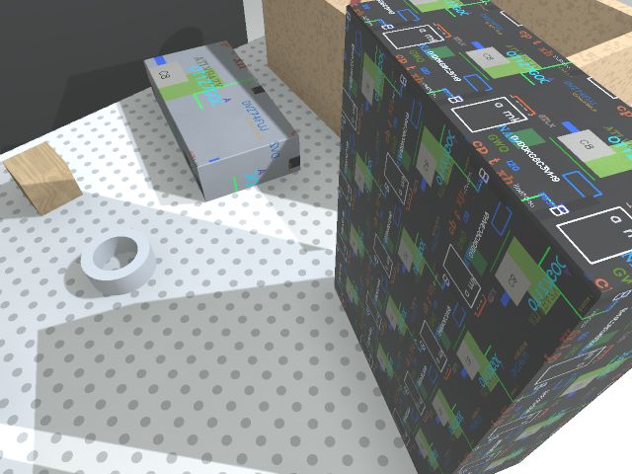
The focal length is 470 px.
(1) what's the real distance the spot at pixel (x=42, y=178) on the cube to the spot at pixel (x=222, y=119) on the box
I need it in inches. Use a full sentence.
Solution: The 3D distance between the spot at pixel (x=42, y=178) on the cube and the spot at pixel (x=222, y=119) on the box comes to 6 inches.
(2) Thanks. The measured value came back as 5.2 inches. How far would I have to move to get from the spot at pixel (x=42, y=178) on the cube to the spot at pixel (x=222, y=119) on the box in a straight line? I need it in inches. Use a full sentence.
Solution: Between the spot at pixel (x=42, y=178) on the cube and the spot at pixel (x=222, y=119) on the box, the distance is 5.2 inches.
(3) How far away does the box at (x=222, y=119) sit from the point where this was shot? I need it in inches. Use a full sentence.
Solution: The box at (x=222, y=119) has a depth from the camera of 14.1 inches.
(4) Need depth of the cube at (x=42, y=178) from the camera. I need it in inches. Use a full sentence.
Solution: In camera coordinates, the cube at (x=42, y=178) has a depth of 12.9 inches.
